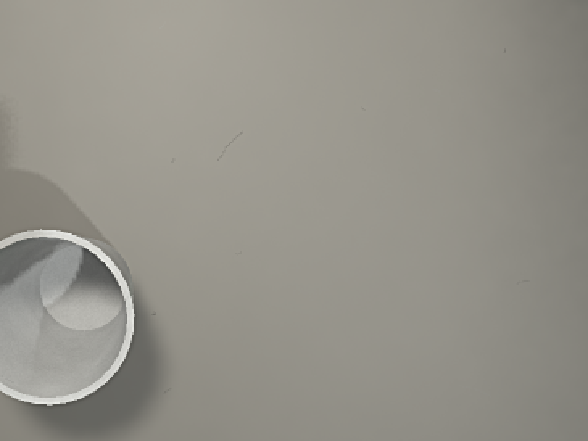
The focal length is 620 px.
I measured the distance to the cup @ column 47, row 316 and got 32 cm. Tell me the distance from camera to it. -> 32 cm
